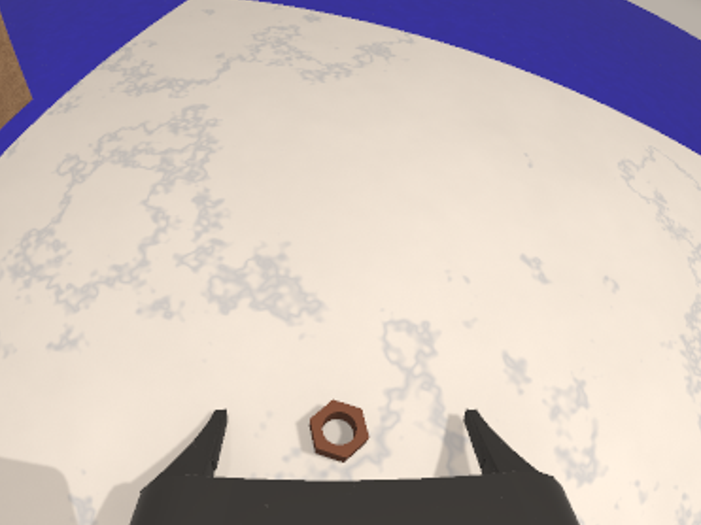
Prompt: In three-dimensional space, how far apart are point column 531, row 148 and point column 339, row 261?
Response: 6.2 in

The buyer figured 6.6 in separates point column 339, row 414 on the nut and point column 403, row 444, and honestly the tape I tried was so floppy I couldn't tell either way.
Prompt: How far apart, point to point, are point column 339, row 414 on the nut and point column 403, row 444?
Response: 1.1 in

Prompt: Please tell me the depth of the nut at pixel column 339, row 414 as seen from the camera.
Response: 6.4 in

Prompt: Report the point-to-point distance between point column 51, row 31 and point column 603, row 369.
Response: 109 in

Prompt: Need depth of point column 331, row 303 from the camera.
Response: 7.8 in

